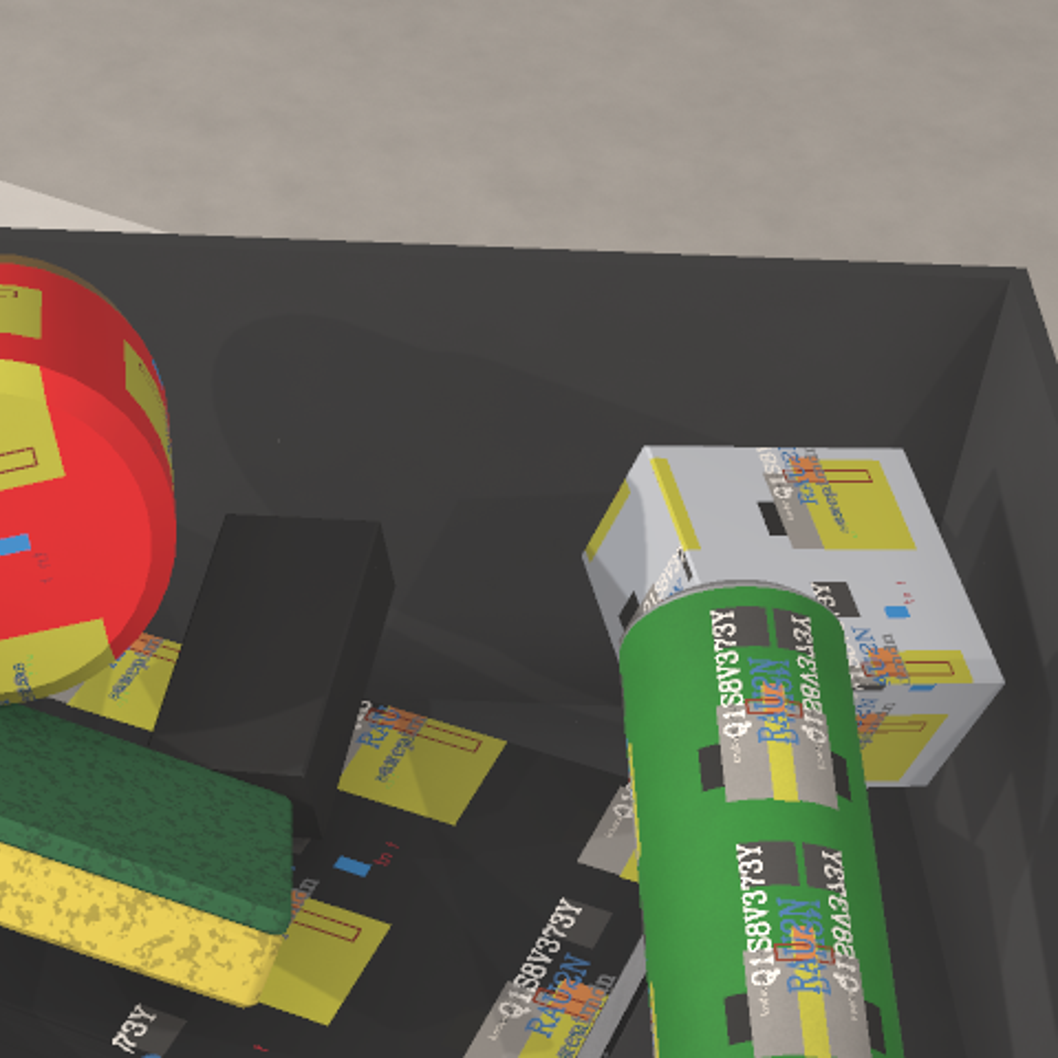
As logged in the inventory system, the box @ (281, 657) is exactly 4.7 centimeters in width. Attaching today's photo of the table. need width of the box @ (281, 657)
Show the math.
Physical size = 4.7 cm (as stated)
No estimate is needed, so the answer is 4.7 cm.
